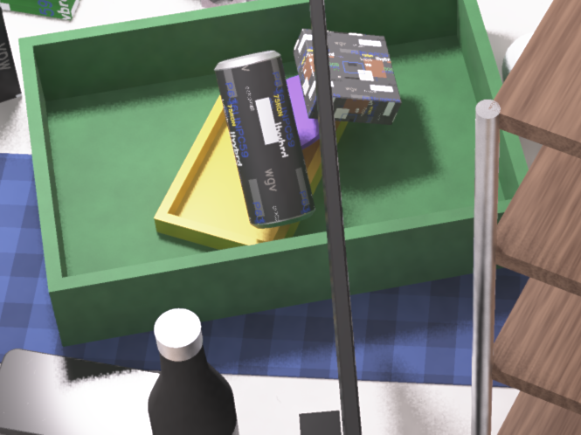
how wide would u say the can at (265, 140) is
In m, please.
approx. 0.05 metres
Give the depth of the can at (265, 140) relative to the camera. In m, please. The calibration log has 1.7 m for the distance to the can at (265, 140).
1.7 metres
